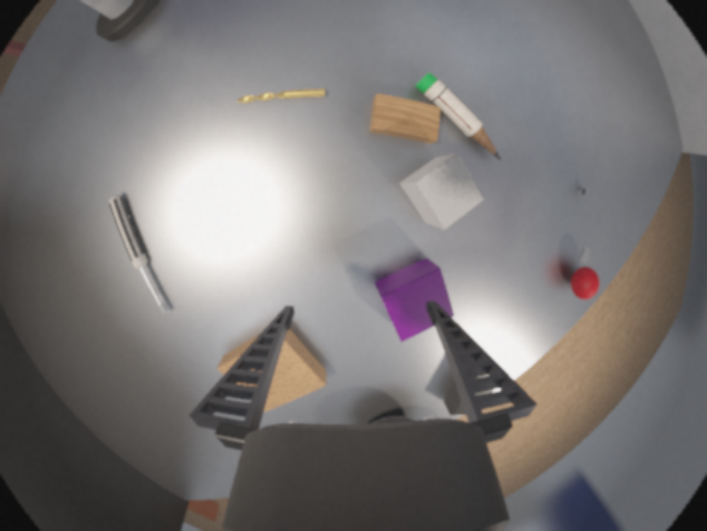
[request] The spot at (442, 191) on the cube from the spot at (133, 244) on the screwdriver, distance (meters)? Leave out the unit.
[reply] 0.267
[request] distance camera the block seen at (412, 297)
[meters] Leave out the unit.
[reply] 0.197
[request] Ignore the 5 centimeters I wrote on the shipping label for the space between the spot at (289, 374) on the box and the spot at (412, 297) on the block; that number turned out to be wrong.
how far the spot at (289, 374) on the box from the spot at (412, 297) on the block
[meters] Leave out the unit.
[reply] 0.13
